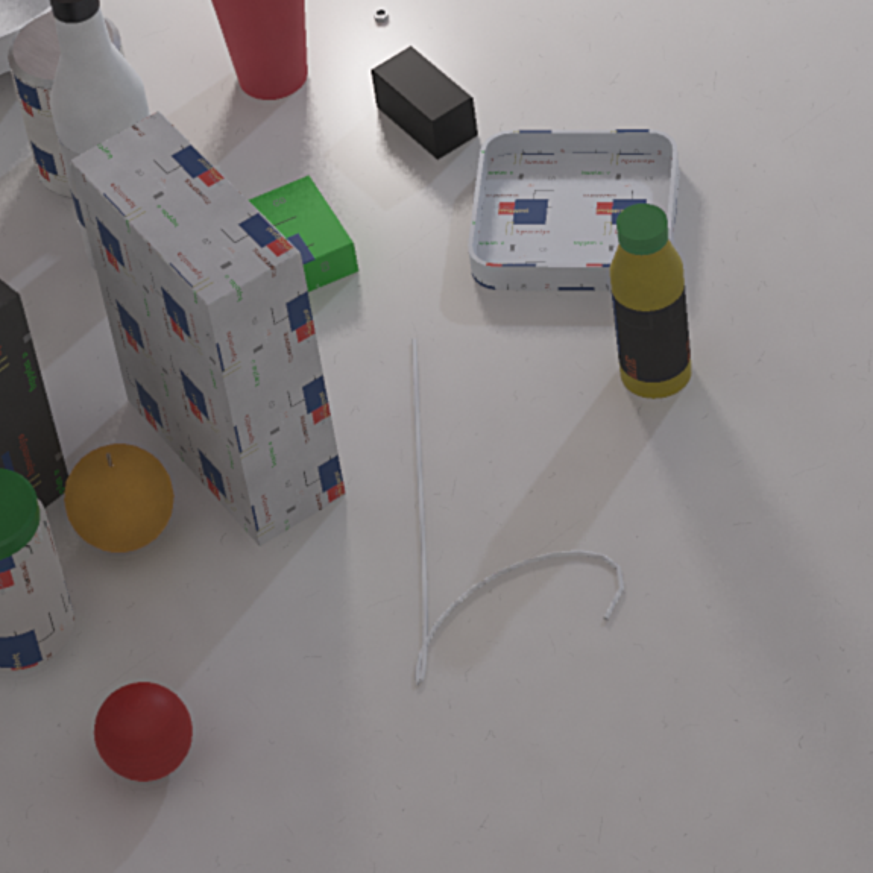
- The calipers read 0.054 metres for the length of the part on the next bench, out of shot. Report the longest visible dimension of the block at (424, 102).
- 0.08 metres
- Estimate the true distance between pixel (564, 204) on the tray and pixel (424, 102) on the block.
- 0.11 metres
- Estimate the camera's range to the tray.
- 2.46 metres
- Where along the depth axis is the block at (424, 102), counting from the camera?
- 2.5 metres
